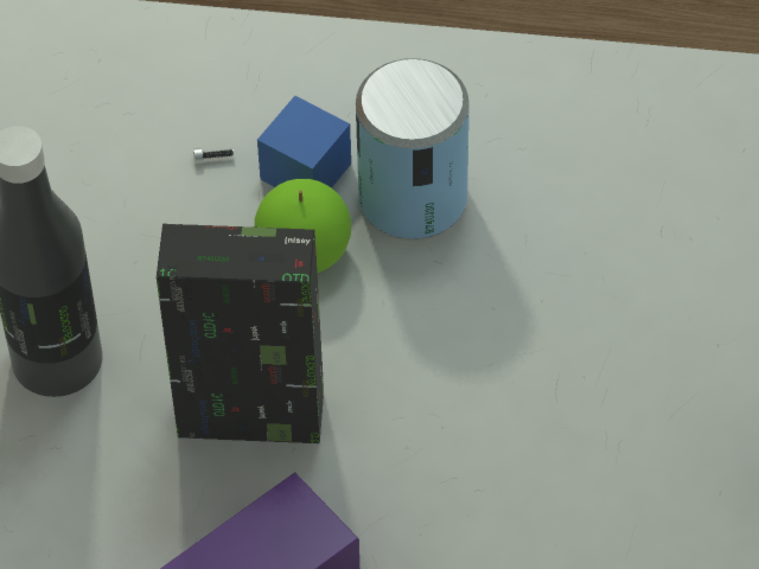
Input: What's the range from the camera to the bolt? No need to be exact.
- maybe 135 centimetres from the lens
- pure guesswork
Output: Around 203 centimetres.
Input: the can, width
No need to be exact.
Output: Something like 7 centimetres.
